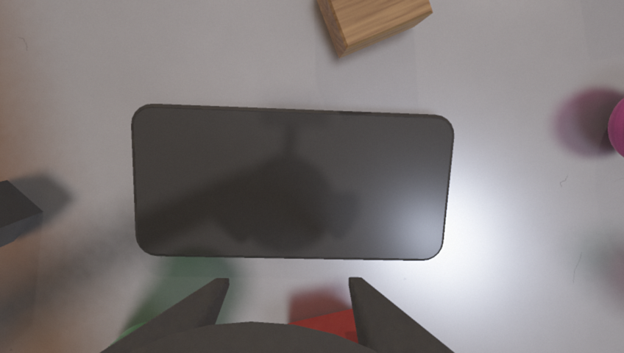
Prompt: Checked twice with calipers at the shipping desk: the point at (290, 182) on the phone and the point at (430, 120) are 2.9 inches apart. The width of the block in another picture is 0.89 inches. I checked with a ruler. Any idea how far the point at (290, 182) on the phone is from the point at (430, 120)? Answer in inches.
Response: 2.9

